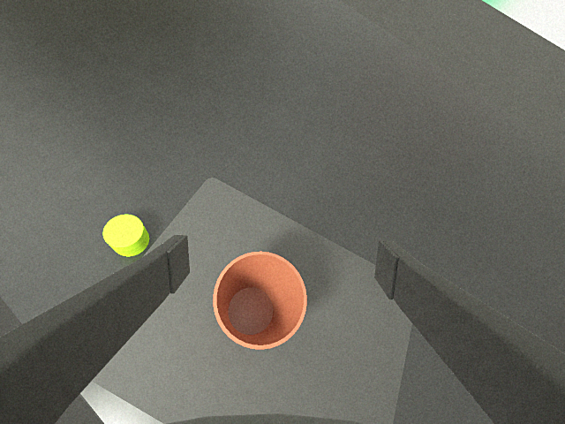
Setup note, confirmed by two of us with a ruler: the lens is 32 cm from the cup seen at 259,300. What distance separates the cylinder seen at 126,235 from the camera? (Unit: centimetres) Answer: That's 29.7 cm.
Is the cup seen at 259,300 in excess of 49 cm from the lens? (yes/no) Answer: No.
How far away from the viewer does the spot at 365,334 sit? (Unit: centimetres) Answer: The camera is 33.2 cm from the spot at 365,334.
